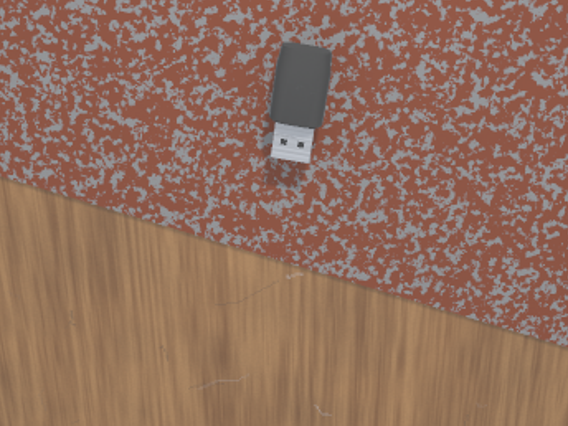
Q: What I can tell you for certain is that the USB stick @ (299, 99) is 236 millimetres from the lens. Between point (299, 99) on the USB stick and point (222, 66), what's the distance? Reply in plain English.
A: The direct distance between point (299, 99) on the USB stick and point (222, 66) works out to 27 millimetres.
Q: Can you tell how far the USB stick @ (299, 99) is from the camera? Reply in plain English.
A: The range from the camera to the USB stick @ (299, 99) is 236 millimetres.
